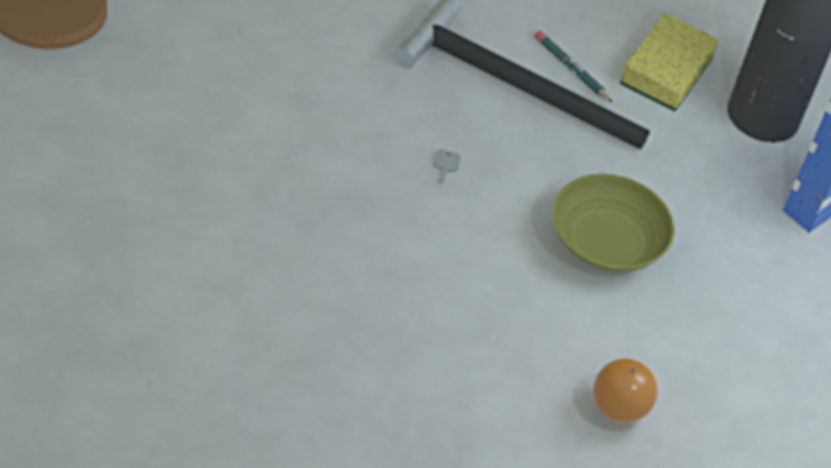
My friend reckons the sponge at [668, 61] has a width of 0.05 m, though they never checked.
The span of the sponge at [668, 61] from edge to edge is 0.08 m.
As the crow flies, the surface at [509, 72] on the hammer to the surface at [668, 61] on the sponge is 0.19 m.
